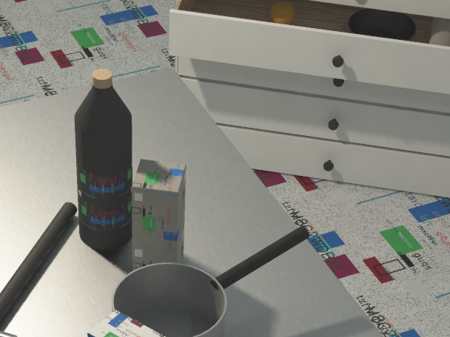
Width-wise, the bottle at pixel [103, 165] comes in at 0.09 m.
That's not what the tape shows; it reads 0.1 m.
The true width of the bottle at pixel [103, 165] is 0.1 m.
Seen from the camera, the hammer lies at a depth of 2.47 m.
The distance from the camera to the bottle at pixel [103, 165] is 2.46 m.
